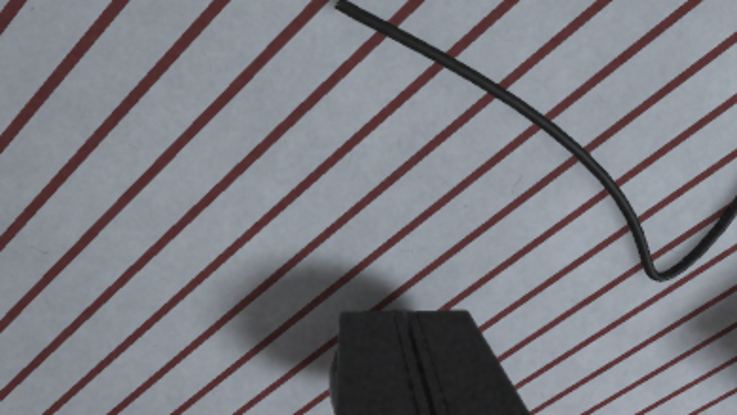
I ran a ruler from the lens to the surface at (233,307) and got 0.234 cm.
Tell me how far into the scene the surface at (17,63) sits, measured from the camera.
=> 0.174 meters
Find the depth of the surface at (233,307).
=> 0.234 cm can't be right. It looks like about 0.234 meters.
